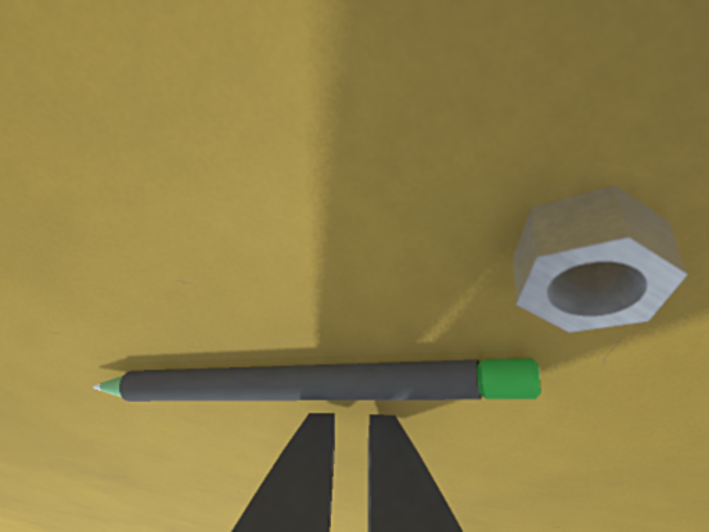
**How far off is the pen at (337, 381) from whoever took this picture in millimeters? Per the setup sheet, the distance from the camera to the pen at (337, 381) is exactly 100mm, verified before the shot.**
100mm

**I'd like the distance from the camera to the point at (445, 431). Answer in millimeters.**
~125mm

